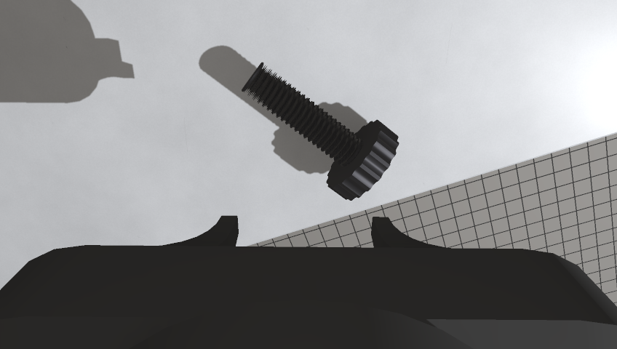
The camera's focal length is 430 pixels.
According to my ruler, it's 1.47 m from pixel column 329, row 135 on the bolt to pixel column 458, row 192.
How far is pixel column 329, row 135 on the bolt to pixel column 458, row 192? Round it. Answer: 1.47 m, going by the figure you gave.
